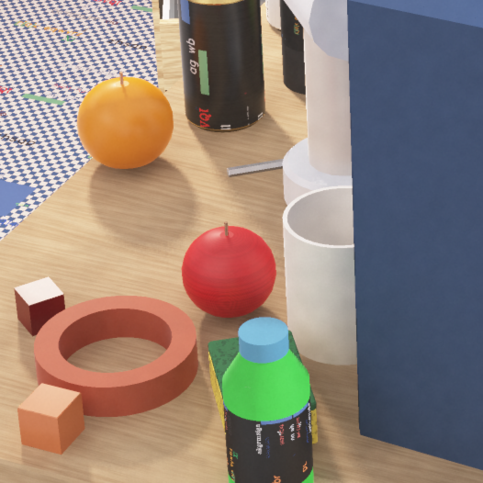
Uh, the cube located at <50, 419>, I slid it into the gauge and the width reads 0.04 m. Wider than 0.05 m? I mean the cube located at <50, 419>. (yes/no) No
